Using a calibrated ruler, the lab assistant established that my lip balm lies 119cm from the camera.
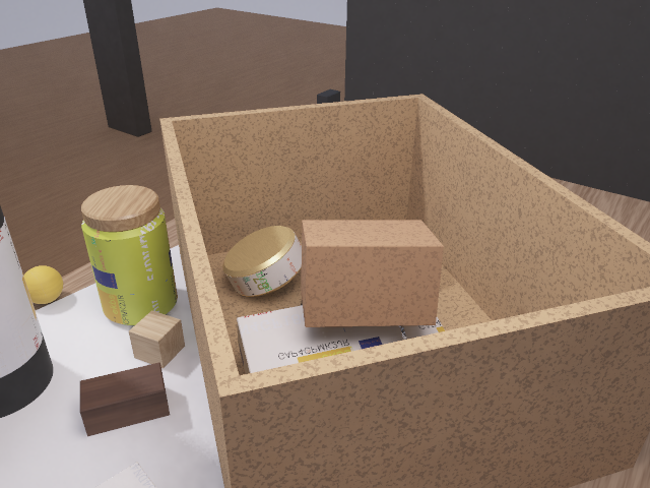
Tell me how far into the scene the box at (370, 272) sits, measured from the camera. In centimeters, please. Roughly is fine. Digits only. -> 44
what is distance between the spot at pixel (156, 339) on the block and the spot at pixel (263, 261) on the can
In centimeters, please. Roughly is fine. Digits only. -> 13
